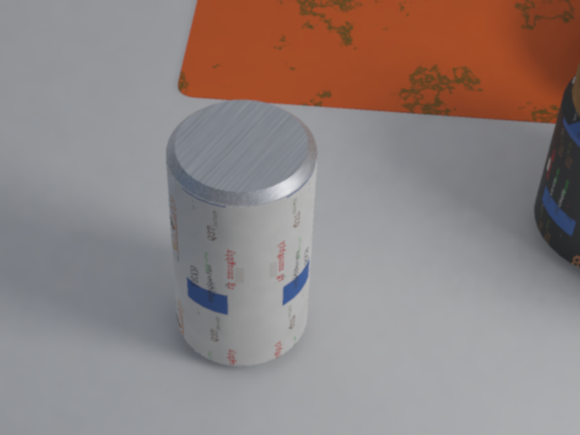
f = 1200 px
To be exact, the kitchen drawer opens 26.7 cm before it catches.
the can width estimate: 6.3 cm
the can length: 13.2 cm
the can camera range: 51.2 cm
